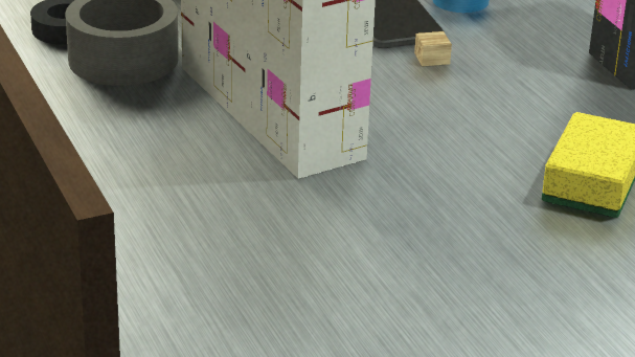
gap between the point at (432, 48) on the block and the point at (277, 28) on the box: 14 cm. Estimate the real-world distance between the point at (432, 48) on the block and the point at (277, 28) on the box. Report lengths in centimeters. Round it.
Using the given value, 14 cm.

